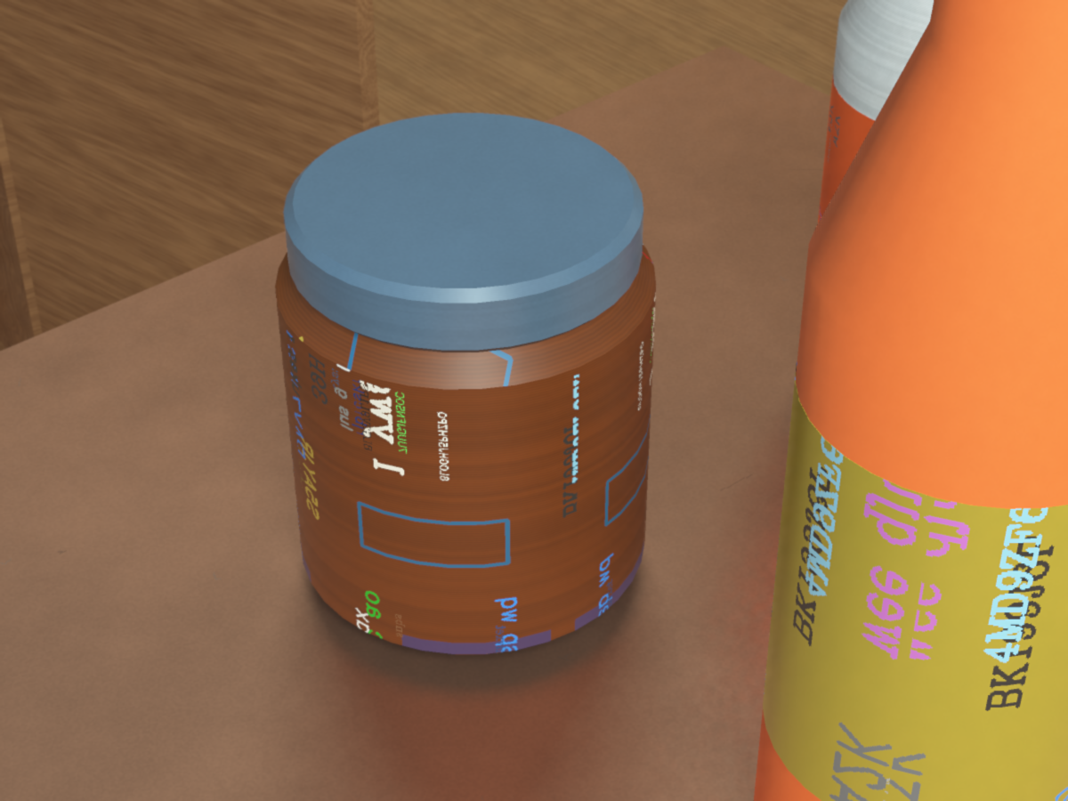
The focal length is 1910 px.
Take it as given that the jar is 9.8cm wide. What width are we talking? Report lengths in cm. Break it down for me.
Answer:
Actual size ≈ 9.8 cm (given)
So the width is 9.8 cm.
